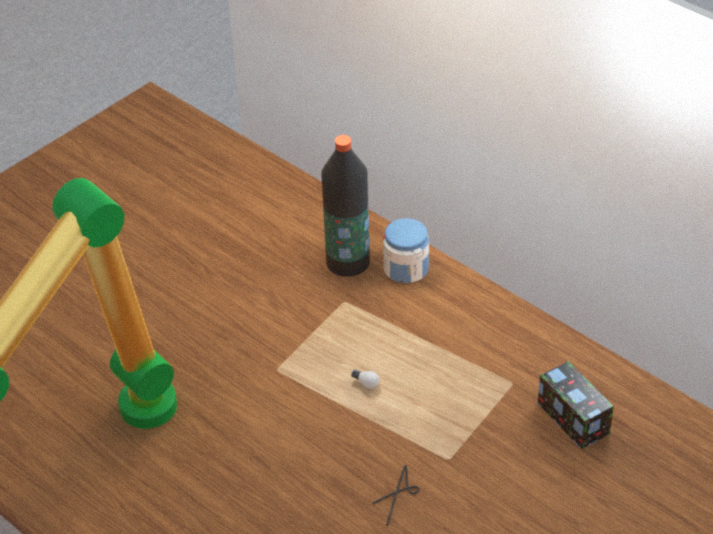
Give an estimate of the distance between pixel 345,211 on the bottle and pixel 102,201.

Going straight from pixel 345,211 on the bottle to pixel 102,201 covers 64 cm.

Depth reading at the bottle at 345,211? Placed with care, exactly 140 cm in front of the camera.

The distance from the camera to the bottle at 345,211 is 140 cm.

